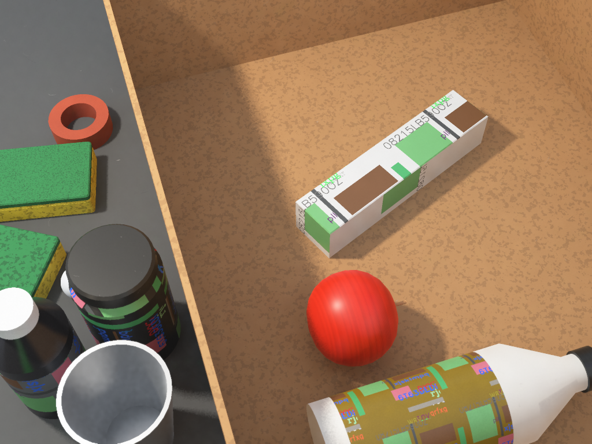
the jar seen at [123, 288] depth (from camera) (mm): 514
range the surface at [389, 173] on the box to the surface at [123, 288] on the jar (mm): 248
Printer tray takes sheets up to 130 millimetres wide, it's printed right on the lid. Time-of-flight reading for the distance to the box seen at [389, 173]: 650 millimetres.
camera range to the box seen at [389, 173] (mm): 650
